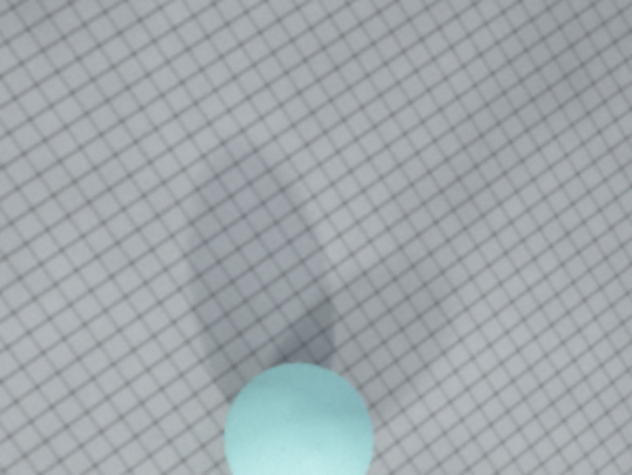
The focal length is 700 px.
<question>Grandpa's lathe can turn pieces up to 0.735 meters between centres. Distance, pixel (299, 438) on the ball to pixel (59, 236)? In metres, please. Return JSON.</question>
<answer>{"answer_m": 0.125}</answer>
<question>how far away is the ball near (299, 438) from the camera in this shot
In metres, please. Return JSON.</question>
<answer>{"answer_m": 0.234}</answer>
